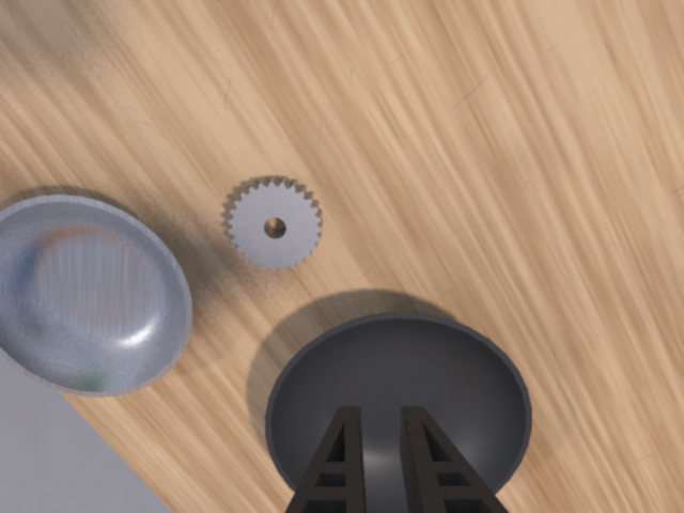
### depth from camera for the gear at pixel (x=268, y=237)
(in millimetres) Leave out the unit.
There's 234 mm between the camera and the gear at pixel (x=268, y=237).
234

